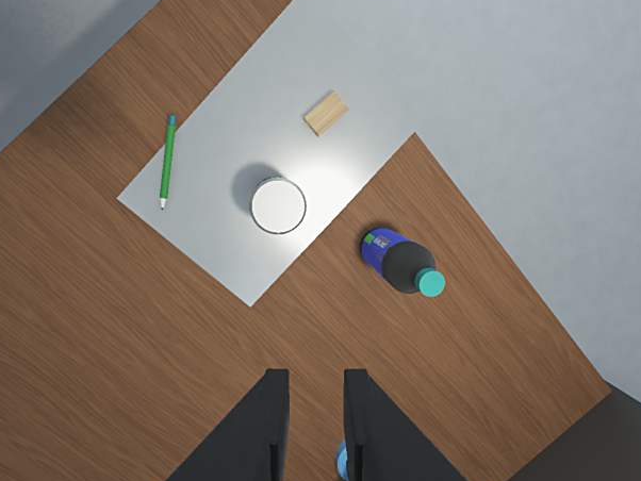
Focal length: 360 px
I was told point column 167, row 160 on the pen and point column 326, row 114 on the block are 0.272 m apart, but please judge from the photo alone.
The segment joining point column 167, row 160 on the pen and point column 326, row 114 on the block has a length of 0.242 m.
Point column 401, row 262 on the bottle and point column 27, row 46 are 0.794 m apart.
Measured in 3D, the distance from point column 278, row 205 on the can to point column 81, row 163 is 0.307 m.
